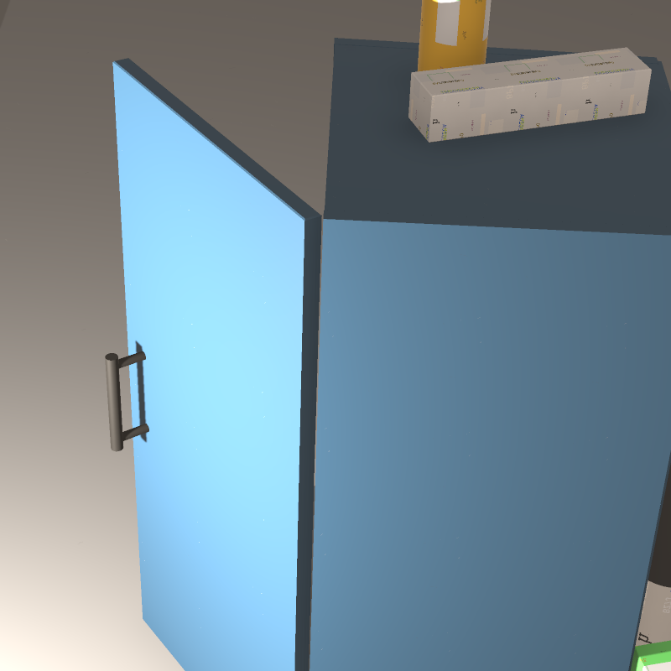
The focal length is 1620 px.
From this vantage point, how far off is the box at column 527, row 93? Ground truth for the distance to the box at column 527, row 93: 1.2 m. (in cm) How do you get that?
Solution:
Depth ≈ 120.0 cm, as given
Answer: 120.0 cm
